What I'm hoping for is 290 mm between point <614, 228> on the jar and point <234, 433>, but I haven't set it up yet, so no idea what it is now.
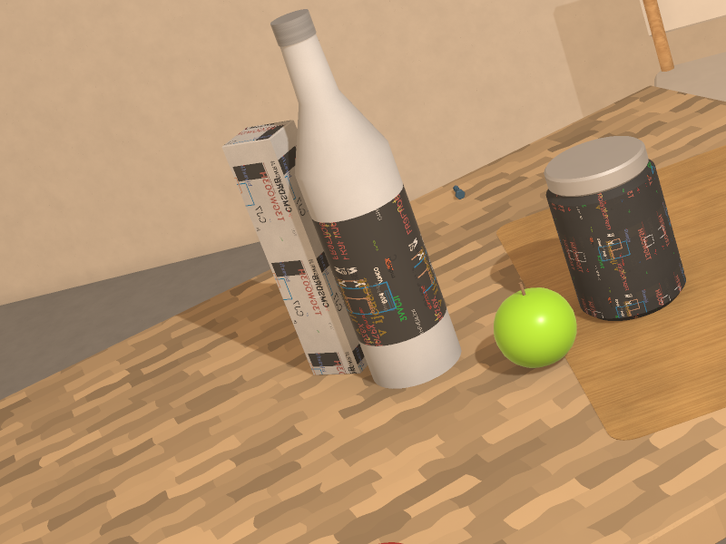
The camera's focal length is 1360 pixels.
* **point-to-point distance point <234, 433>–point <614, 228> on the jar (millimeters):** 347
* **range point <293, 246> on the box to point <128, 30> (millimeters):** 2990
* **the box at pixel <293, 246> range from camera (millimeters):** 1088
